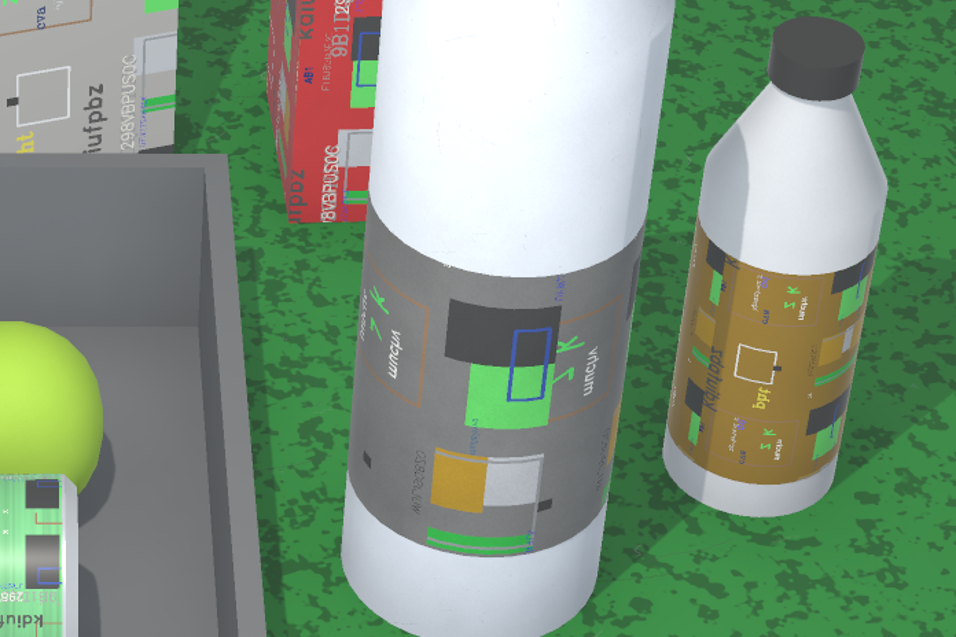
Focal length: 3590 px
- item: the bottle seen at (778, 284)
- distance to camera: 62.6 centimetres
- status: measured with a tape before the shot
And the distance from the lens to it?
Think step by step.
Distance = 62.6 cm (from the question)
Answer: 62.6 cm
